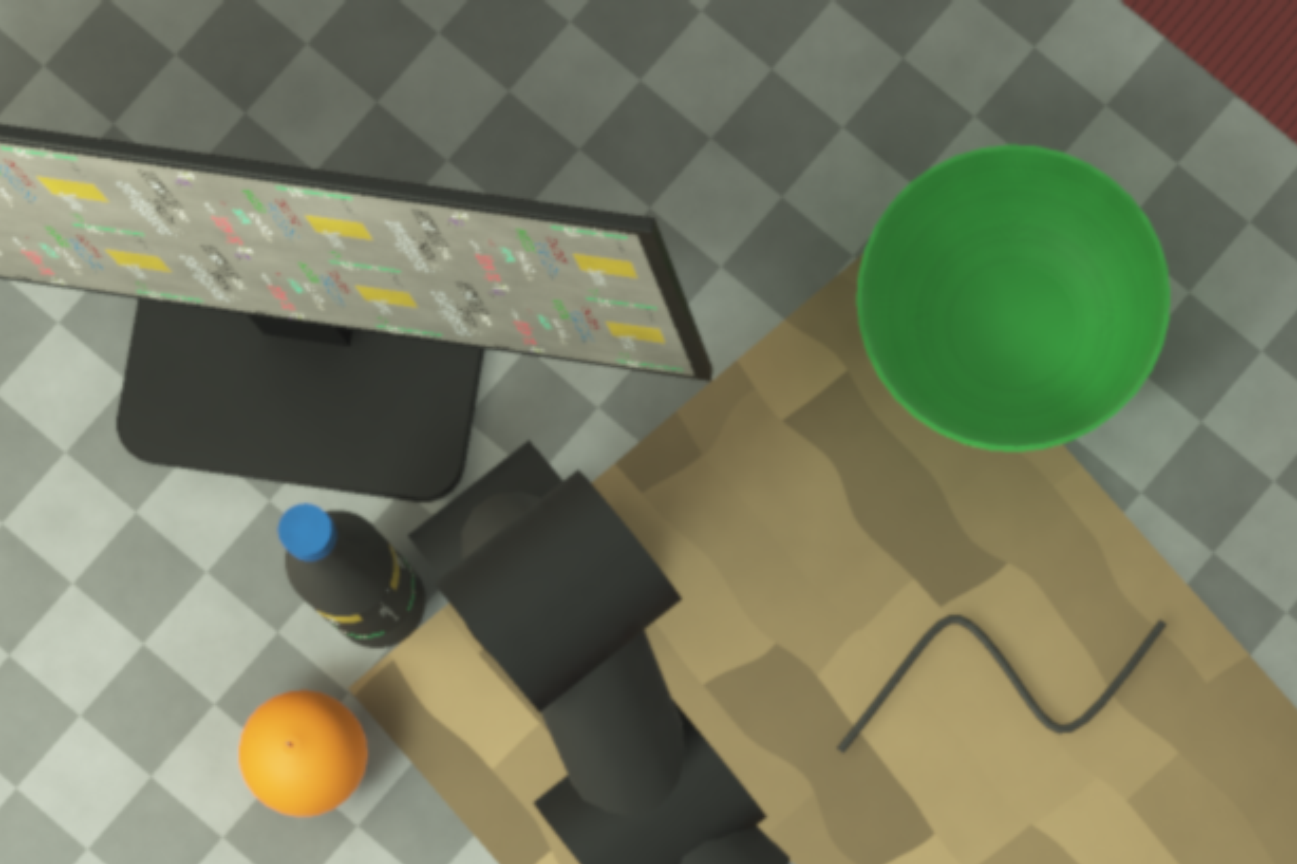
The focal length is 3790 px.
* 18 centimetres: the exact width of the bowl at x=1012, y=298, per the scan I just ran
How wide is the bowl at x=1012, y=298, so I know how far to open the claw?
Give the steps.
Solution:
Actual size = 18.0 cm (from the question)
Answer: 18.0 cm
